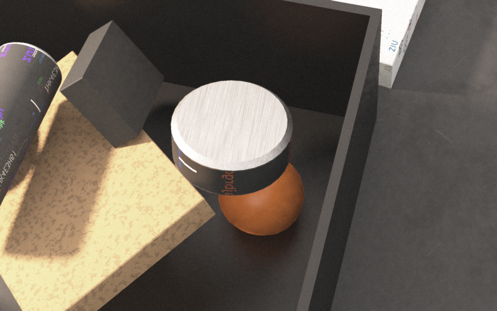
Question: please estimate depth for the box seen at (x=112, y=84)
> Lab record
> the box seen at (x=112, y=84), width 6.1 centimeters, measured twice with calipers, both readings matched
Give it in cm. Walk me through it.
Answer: Real span = 6.1 cm (as stated)
Endpoints: (80, 50), (146, 117)
Span in pixels = sqrt((146 - 80)^2 + (117 - 50)^2) = 94 px
Focal length ≈ 1110 px
Distance from the camera = focal length * real span / span in pixels = 1110 * 6.1 / 94 = 72.0 cm
